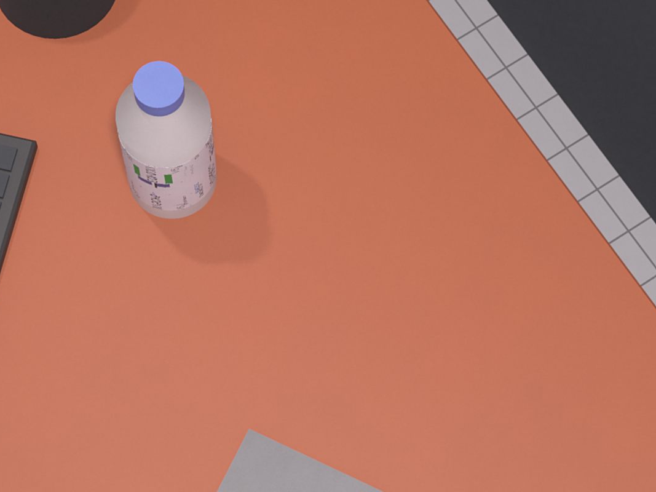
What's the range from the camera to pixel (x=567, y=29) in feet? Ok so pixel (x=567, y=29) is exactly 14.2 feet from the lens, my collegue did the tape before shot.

14.2 feet

